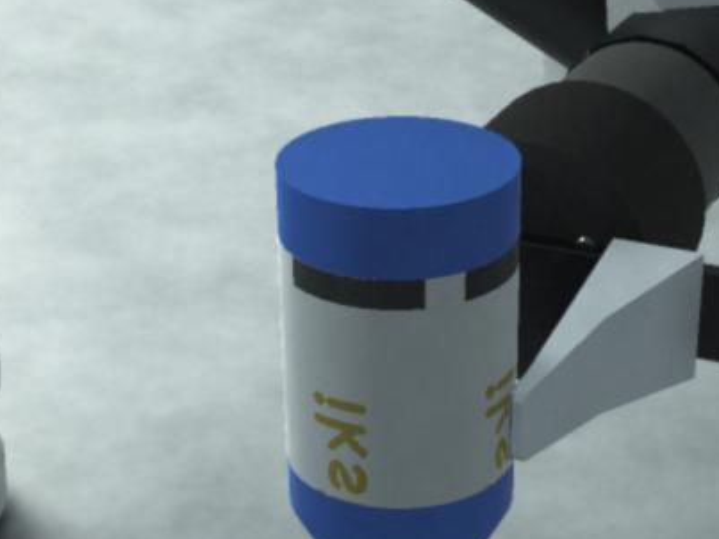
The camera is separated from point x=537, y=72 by 146.2 centimeters.
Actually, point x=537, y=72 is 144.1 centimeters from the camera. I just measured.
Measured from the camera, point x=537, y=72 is 144.1 centimeters away.
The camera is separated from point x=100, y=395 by 103.1 centimeters.
